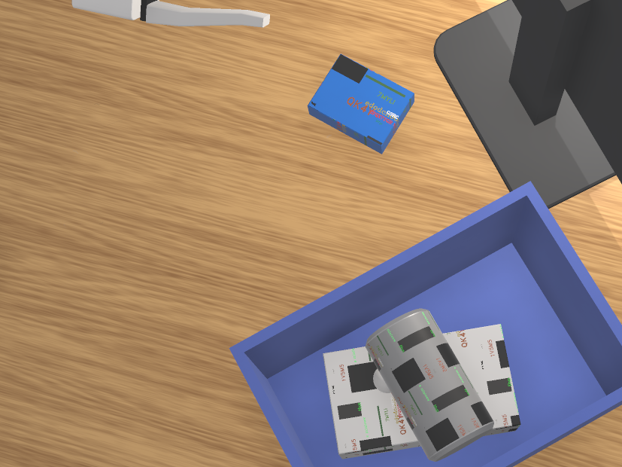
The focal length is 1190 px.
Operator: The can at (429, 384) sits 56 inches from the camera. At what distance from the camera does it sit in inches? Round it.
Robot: 56
